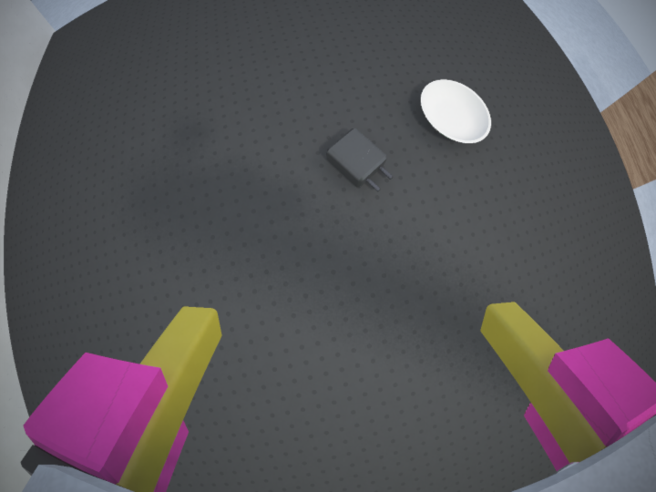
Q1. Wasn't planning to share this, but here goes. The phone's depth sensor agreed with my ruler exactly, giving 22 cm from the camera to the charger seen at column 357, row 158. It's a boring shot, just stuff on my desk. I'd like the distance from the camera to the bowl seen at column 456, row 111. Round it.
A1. 25 cm

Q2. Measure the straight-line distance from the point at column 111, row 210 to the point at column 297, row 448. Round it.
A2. 26 cm

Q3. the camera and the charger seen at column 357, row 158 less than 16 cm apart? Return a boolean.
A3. false

